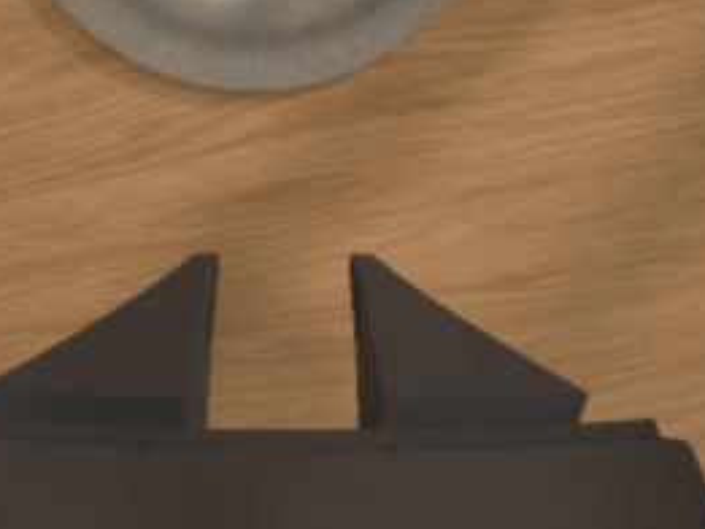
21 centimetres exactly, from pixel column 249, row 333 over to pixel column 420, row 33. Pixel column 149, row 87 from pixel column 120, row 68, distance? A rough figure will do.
About 2 centimetres
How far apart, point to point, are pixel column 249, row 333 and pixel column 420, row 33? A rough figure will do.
21 centimetres
